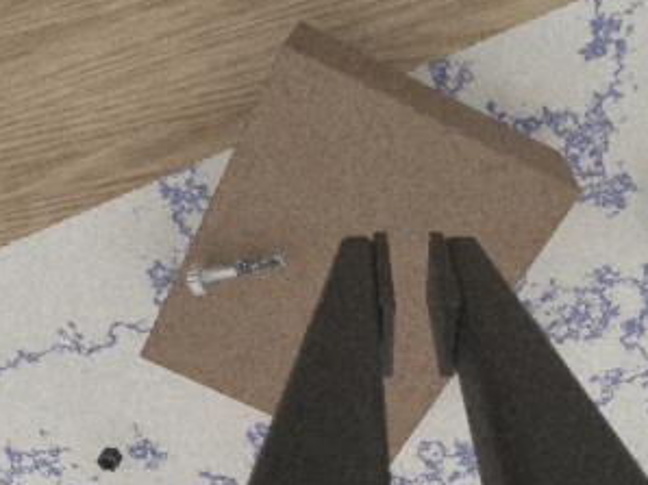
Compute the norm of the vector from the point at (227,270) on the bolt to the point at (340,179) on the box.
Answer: 1.9 in
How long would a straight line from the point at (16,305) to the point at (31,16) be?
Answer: 5 in
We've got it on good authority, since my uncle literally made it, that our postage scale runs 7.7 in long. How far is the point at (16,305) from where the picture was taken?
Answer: 12.2 in
